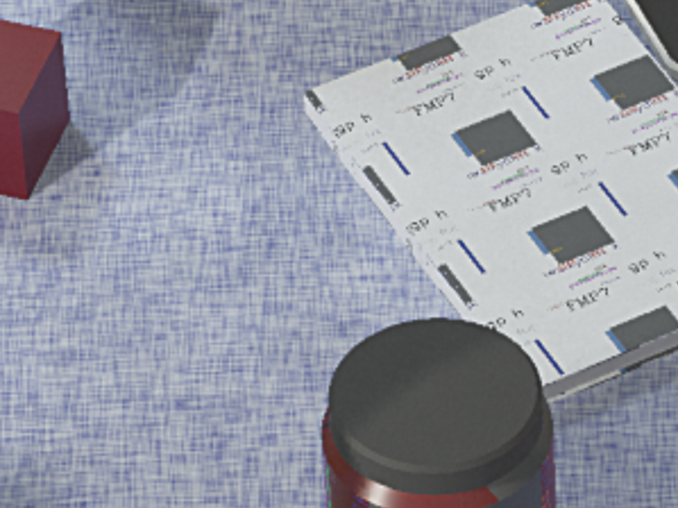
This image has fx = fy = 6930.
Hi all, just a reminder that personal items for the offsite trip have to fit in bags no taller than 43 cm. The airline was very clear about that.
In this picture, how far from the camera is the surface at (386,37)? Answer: 278 cm
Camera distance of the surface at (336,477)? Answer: 243 cm
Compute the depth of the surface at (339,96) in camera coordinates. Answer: 274 cm
